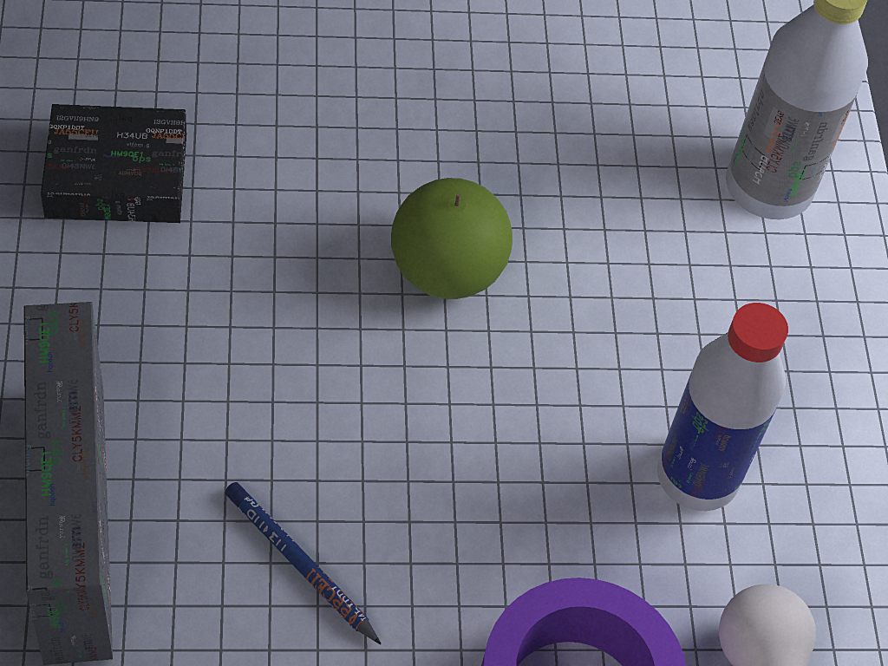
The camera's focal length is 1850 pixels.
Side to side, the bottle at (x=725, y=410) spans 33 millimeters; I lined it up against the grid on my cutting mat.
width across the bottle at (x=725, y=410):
33 millimeters.
